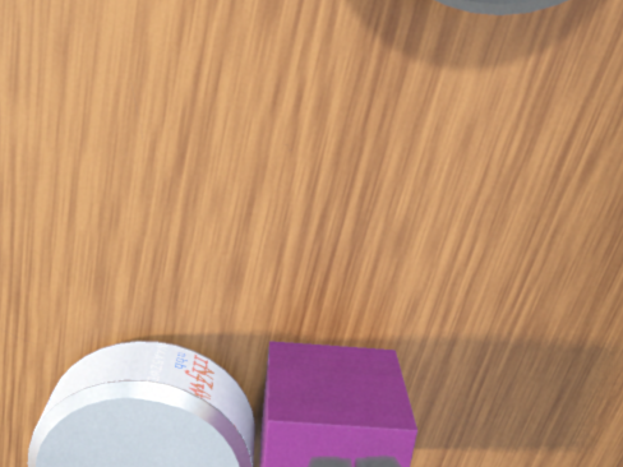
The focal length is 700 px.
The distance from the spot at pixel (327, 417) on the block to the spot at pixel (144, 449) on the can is 7 centimeters.
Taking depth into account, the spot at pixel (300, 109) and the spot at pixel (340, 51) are 2.3 centimeters apart.
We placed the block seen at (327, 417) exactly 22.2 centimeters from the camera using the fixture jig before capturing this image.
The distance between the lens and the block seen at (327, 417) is 22.2 centimeters.
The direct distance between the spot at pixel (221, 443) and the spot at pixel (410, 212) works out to 10.2 centimeters.
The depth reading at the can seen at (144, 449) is 23.7 centimeters.
